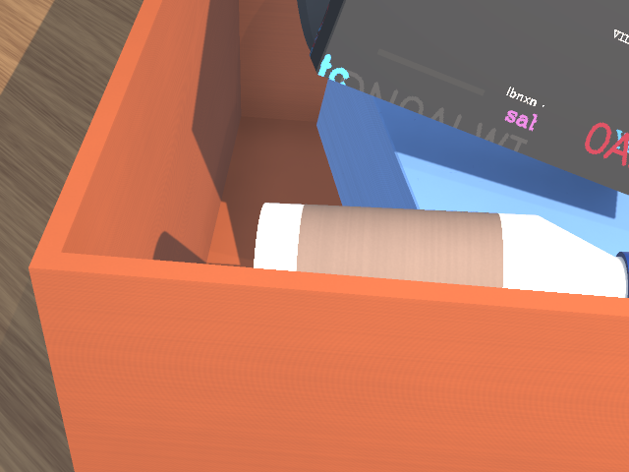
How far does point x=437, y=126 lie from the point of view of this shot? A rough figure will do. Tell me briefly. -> Estimated at 48 cm.
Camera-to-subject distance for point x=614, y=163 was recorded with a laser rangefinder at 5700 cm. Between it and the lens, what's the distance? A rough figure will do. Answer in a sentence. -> 5700 cm can't be right. It looks like about 41 cm.
